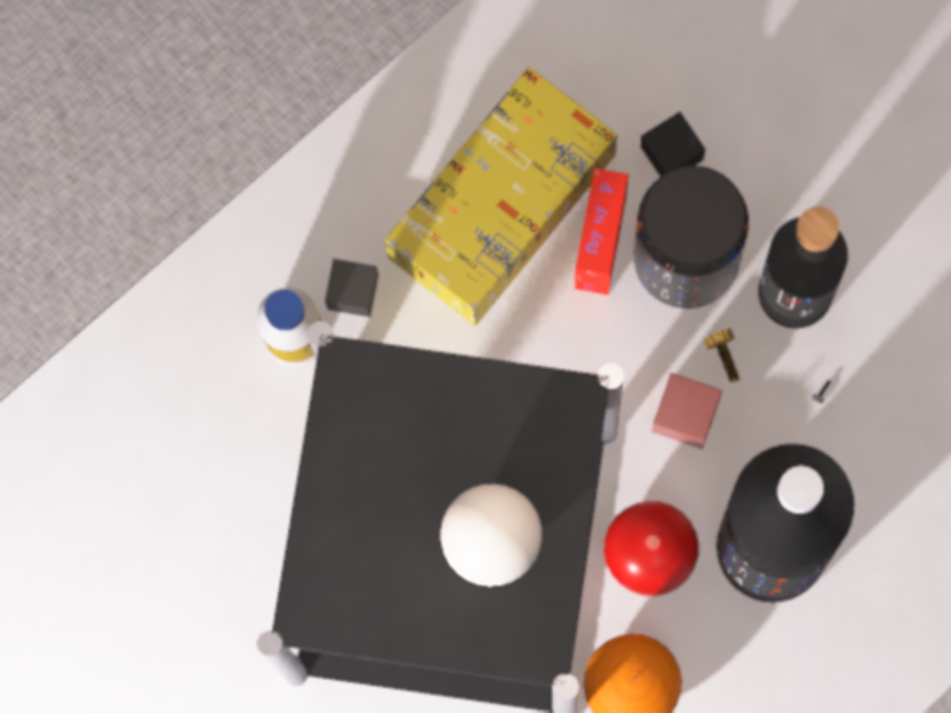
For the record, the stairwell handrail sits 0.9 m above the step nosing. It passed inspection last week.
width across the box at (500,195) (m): 0.1
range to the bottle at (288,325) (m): 2.48
